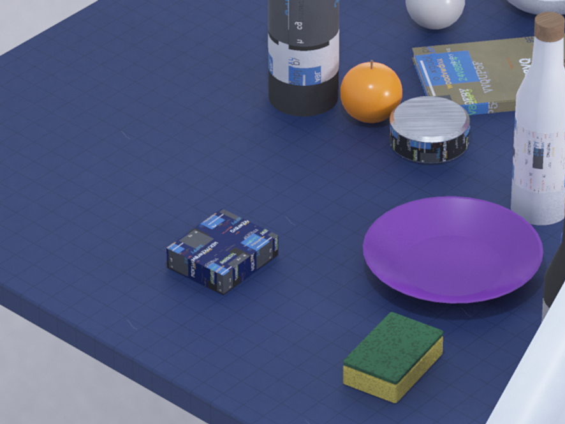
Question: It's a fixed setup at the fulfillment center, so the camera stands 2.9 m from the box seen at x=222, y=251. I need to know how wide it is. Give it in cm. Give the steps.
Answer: Depth = 290.0 cm (as stated)
Edges: (186, 277), (257, 225)
Size in pixels = √((257 − 186)² + (277 − 225)²) = 88 px
Focal length ≈ 3330 px
True size = depth × size in pixels / focal length = 290.0 × 88 / 3330 = 7.7 cm
